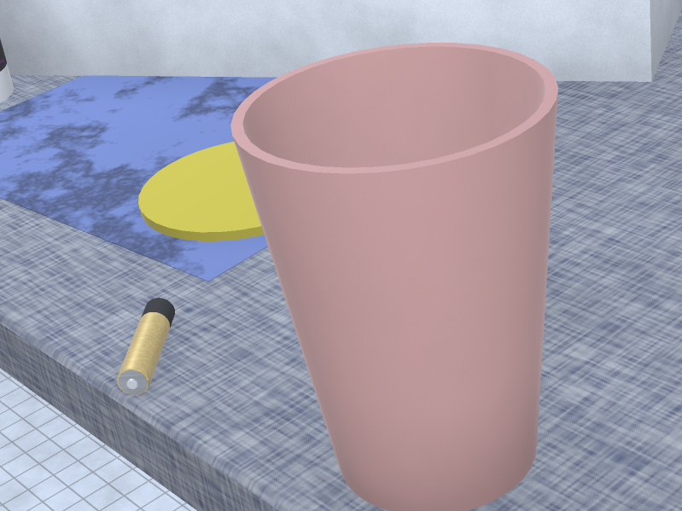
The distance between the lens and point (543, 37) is 584 millimeters.
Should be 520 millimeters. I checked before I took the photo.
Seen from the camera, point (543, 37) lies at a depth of 520 millimeters.
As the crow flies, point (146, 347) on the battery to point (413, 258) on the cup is 134 millimeters.
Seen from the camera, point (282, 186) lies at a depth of 261 millimeters.
